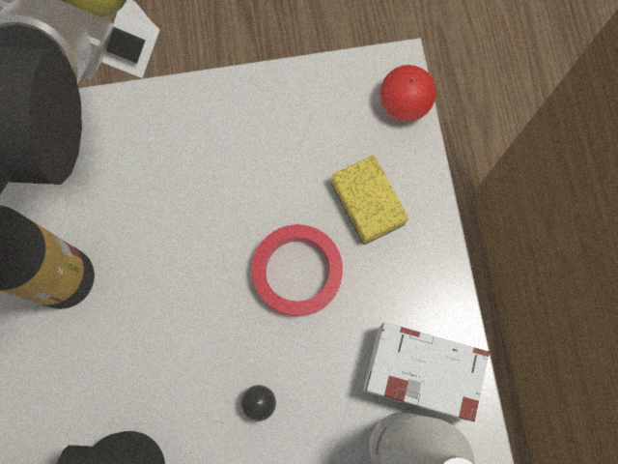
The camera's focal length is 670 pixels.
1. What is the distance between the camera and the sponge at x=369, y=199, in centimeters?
79 cm
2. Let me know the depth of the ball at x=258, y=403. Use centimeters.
72.8 cm
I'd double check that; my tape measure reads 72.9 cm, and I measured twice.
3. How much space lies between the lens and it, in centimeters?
72.9 cm
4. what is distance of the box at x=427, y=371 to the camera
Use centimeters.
71.5 cm
